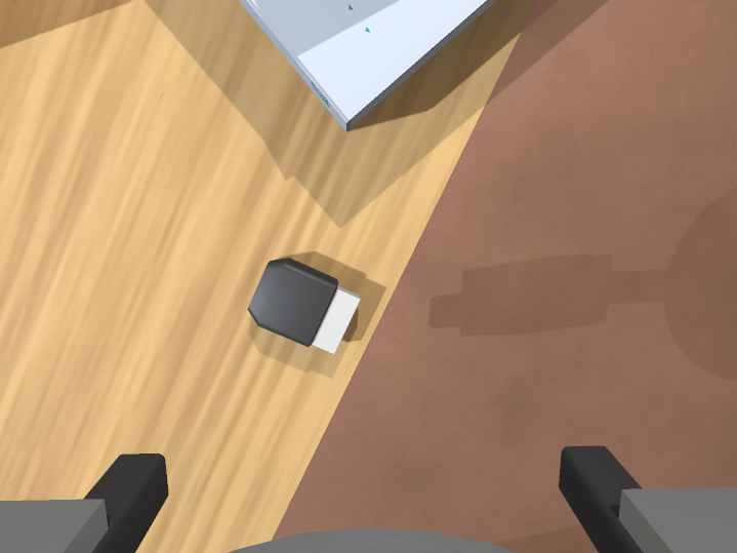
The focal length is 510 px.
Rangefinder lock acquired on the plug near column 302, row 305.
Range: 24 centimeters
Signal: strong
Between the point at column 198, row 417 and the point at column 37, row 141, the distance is 15.2 centimeters.
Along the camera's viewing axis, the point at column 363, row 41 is 19.6 centimeters out.
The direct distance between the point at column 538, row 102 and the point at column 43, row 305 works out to 25.8 centimeters.
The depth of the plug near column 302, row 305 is 24 centimeters.
